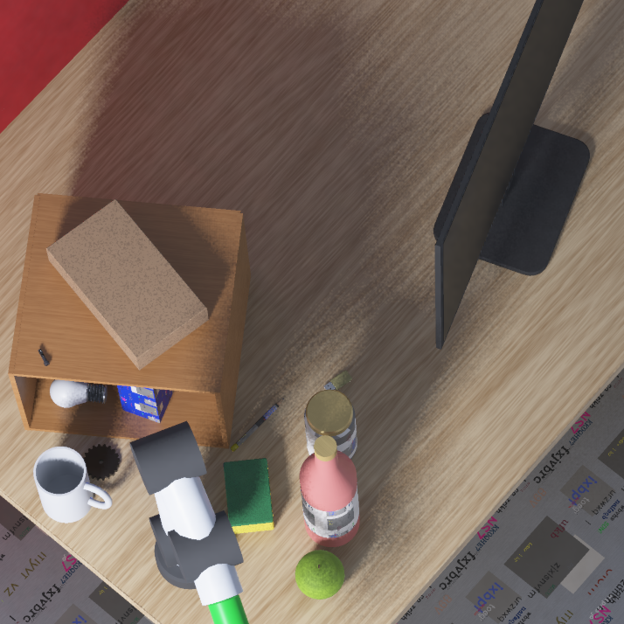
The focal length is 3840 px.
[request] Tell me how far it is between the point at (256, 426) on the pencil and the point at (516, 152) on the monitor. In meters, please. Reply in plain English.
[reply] 0.52 m or so.
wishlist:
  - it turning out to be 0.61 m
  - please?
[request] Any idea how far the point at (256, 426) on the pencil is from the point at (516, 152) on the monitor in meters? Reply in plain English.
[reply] Somewhere around 0.52 m.
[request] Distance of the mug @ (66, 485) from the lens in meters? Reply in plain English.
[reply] Approximately 5.3 m.
